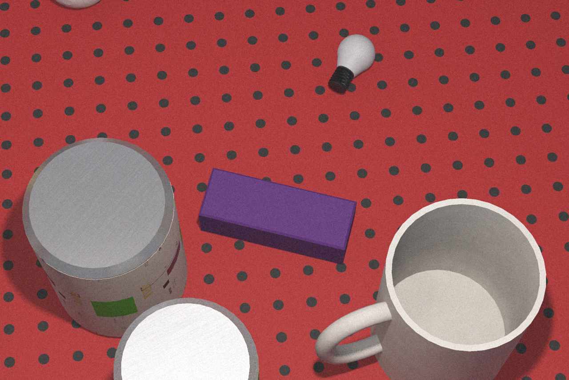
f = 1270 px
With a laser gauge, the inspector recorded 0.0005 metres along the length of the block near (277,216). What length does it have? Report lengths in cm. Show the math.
0.0005 metres can't be right, so I'll go by the picture.
Depth ≈ 70.2 cm
Edge pixels: (204, 198), (349, 233)
Apparent size = √((349 - 204)² + (233 - 198)²) = 149 px
True size = depth × apparent size / focal length = 70.2 × 149 / 1270 = 8.2 cm
